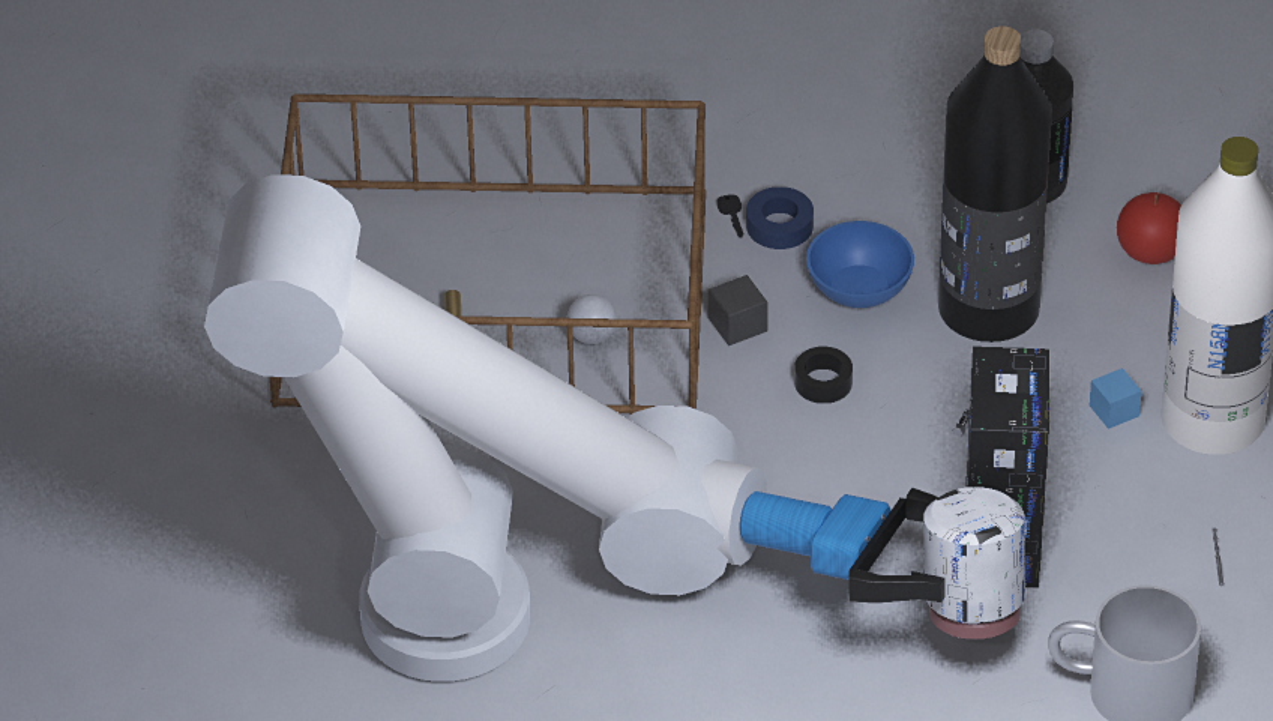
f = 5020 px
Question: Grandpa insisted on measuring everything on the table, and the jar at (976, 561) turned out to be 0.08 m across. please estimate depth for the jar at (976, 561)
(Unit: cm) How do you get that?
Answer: Actual size = 8.0 cm (as stated)
Edges: (925, 563), (1024, 563)
Apparent size = 1024 - 925 = 99 px
Depth = focal length * actual size / apparent size = 5020 * 8.0 / 99 = 405.7 cm
